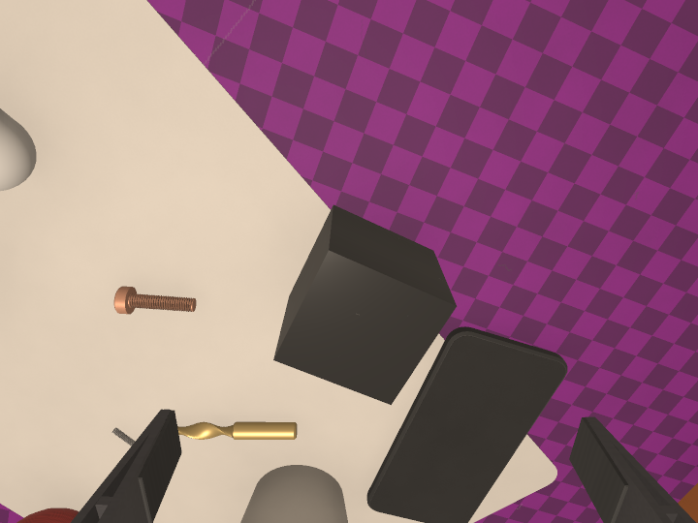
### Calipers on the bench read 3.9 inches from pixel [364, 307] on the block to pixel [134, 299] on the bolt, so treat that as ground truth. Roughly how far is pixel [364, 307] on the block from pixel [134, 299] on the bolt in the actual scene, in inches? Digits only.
3.9

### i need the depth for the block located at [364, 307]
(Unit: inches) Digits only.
5.7

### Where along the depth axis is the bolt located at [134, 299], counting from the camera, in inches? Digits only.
7.3

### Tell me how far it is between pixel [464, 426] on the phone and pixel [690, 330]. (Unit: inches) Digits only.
4.2

